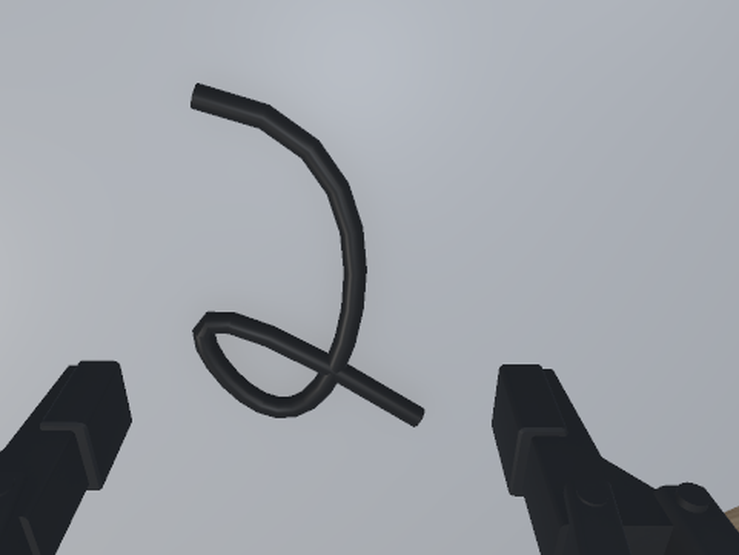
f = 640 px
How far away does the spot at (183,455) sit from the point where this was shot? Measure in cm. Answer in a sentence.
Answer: Measured from the camera, the spot at (183,455) is 20.1 cm away.
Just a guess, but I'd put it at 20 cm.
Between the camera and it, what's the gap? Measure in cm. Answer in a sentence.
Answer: The range from the camera to the spot at (183,455) is 20.1 cm.
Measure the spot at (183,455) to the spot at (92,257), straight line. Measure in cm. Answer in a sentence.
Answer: Between the spot at (183,455) and the spot at (92,257), the distance is 6.9 cm.
